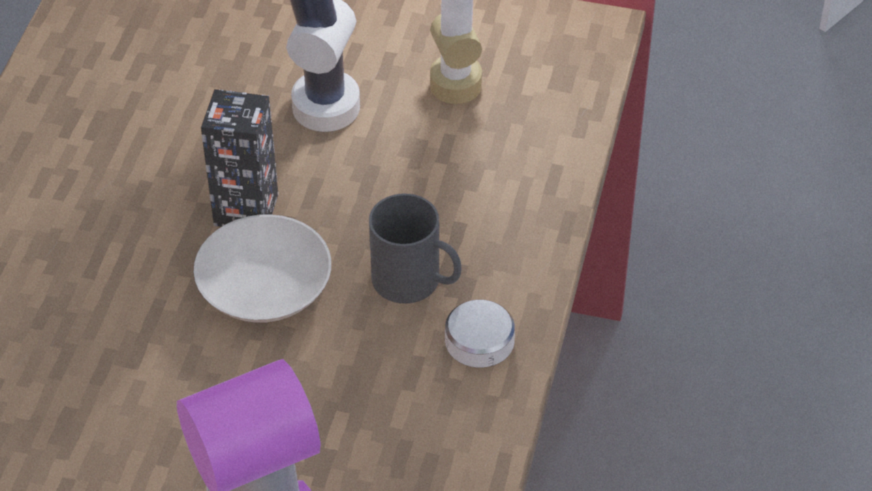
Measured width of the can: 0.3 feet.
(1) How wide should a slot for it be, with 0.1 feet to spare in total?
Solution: 0.4 feet
